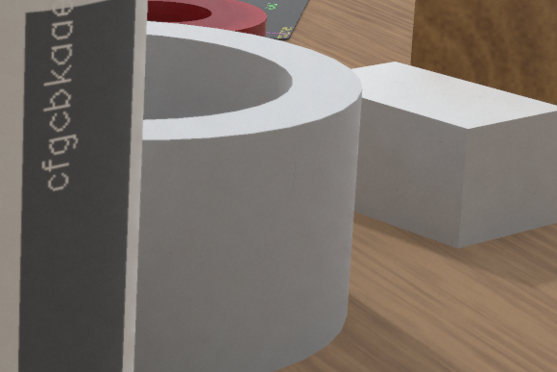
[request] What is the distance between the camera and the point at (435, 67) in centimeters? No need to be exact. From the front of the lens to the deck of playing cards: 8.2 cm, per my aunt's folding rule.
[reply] 55
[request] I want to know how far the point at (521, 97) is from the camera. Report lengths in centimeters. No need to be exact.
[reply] 48
